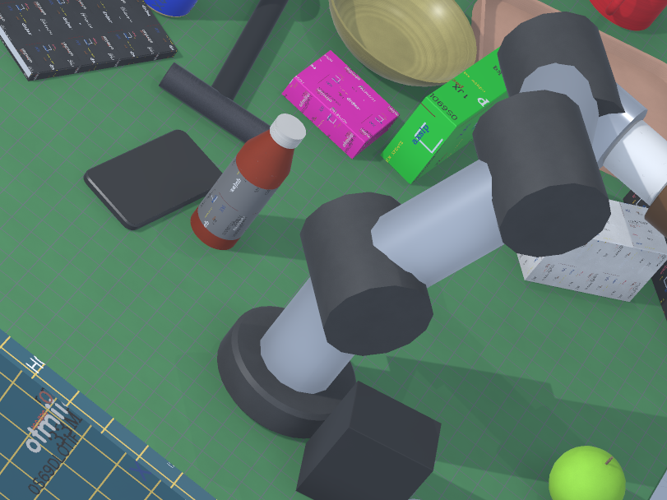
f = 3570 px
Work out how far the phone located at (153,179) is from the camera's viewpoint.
About 3.27m.
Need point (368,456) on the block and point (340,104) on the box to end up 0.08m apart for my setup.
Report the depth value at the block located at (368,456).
About 3.07m.
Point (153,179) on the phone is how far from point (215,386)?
About 0.23m.
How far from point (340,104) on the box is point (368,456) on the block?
About 0.49m.
